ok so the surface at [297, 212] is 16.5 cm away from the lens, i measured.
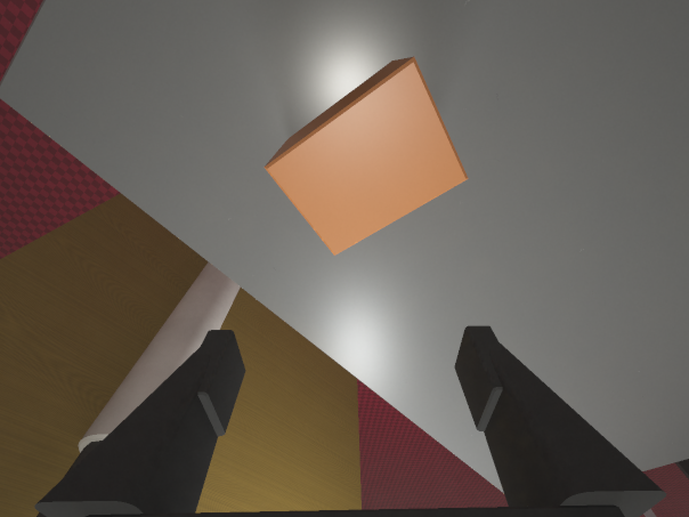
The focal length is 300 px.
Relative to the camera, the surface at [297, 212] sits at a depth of 16.5 cm.
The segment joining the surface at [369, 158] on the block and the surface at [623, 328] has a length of 23.3 cm.
